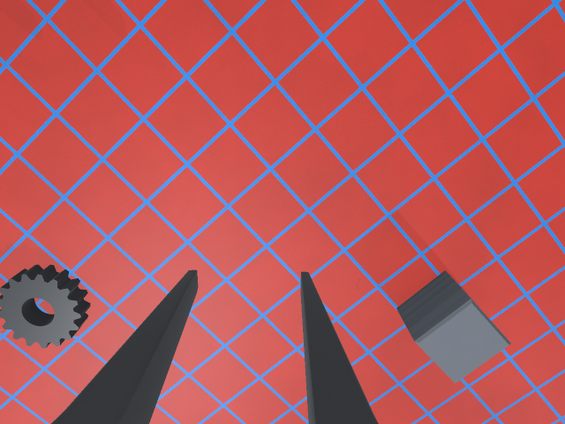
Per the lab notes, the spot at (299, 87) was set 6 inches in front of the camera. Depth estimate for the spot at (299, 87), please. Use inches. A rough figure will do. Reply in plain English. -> The camera is 6 inches from the spot at (299, 87).
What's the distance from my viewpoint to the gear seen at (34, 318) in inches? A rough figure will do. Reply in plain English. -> The camera is 7 inches from the gear seen at (34, 318).
